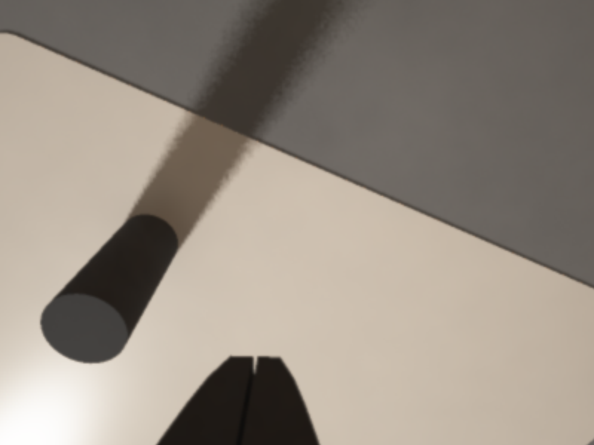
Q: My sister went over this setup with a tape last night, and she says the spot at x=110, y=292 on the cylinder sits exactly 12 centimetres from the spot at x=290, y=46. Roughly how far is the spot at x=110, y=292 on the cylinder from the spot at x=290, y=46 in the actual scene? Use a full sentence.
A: Measured in 3D, the distance from the spot at x=110, y=292 on the cylinder to the spot at x=290, y=46 is 12 centimetres.
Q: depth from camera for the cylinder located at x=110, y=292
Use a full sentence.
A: The distance between the lens and the cylinder located at x=110, y=292 is 14.3 centimetres.
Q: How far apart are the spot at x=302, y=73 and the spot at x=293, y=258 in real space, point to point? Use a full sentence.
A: Between the spot at x=302, y=73 and the spot at x=293, y=258, the distance is 9 centimetres.
